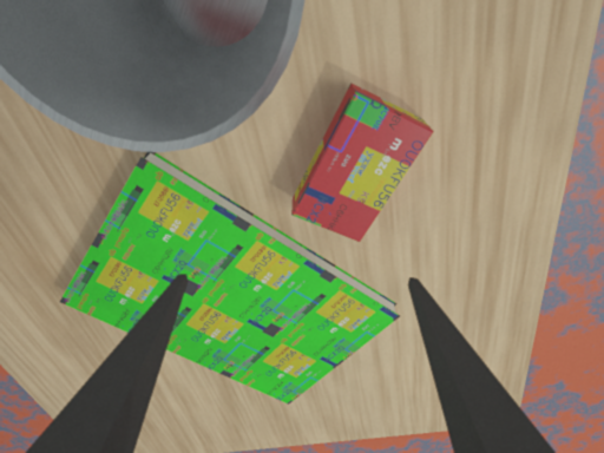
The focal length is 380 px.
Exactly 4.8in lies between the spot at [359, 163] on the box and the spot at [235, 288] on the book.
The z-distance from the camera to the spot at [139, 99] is 5in.
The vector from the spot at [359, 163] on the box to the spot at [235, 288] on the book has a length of 4.8in.
